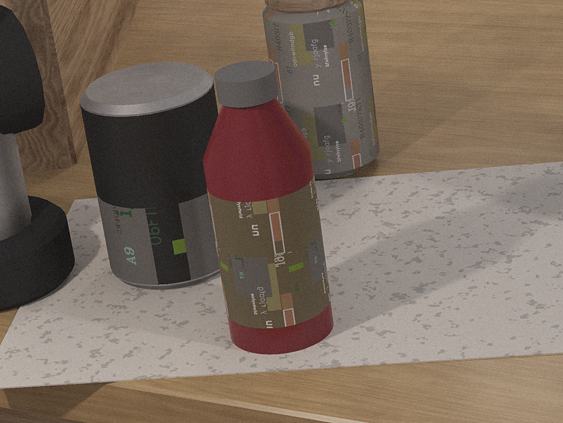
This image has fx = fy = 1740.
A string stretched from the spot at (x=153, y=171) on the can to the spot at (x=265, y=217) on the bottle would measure 10.6 centimetres.
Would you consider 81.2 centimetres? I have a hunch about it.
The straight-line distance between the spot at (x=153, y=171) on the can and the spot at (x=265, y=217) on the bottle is 10.6 centimetres.
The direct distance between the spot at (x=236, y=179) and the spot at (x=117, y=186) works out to 12 centimetres.
